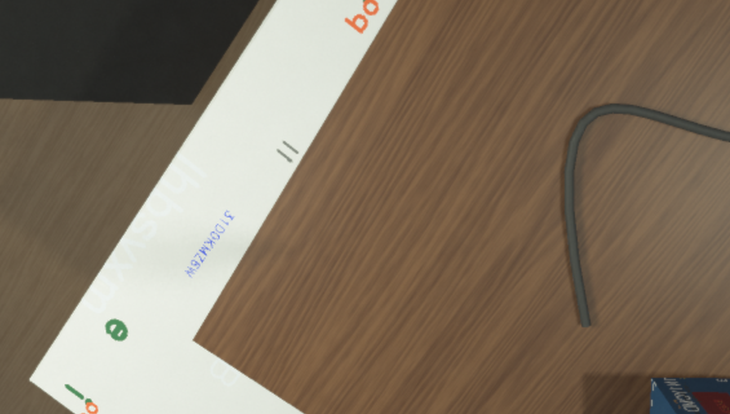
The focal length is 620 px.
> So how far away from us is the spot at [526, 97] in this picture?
30.6 centimeters.
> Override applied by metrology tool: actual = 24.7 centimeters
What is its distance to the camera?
24.7 centimeters.
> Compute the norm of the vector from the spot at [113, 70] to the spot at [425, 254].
54.2 centimeters.
